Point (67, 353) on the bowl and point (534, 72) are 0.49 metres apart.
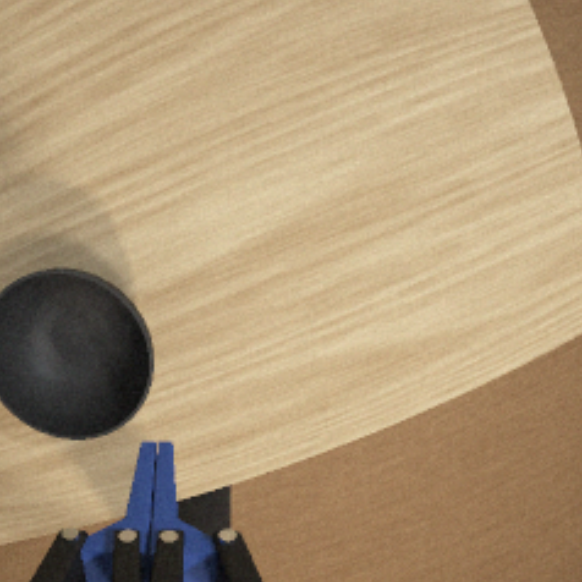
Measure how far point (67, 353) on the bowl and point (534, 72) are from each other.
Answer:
0.49 metres
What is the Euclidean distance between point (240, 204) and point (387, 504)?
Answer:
around 1.221 metres
